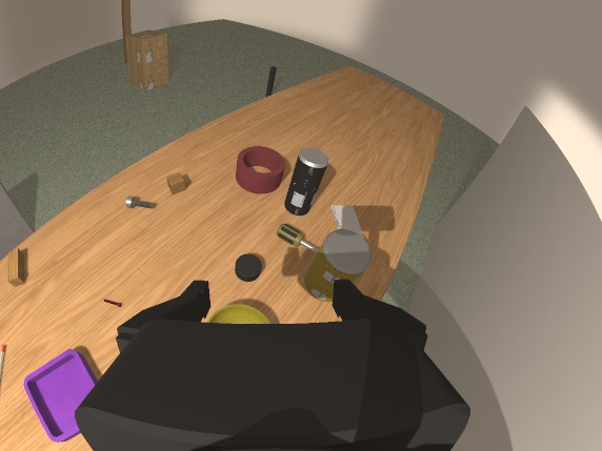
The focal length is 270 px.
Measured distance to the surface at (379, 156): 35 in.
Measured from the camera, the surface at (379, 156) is 35 in away.
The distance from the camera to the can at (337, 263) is 16 in.
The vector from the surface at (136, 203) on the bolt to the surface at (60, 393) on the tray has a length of 17 in.
